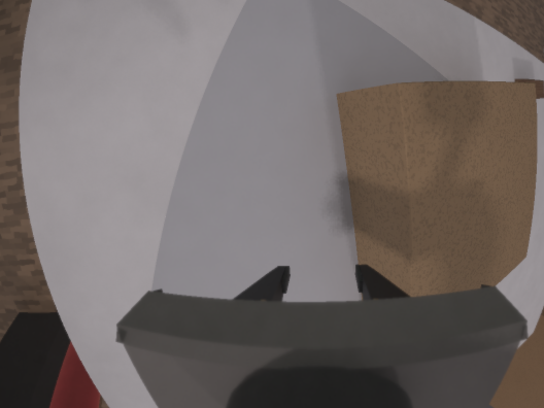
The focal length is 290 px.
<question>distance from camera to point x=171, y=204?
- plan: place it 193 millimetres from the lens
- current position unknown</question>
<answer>Somewhere near 199 millimetres.</answer>
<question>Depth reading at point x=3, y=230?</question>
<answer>886 millimetres or so.</answer>
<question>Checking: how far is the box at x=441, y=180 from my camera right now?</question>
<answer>About 171 millimetres.</answer>
